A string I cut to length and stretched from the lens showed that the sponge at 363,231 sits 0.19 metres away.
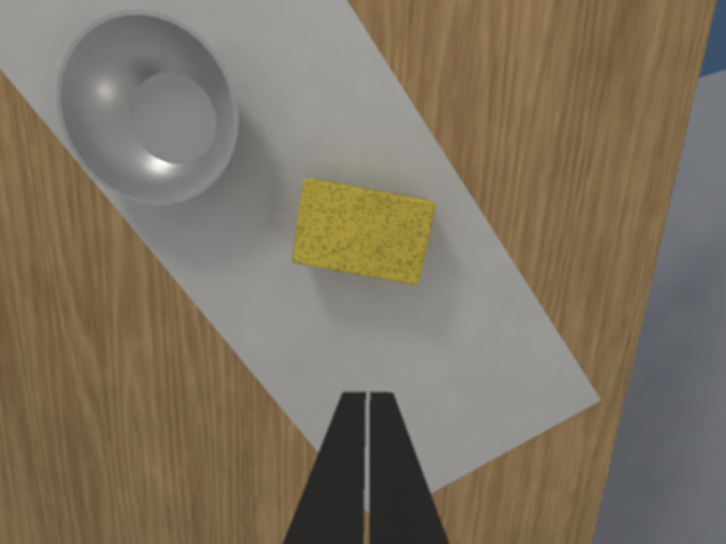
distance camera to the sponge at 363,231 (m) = 0.19
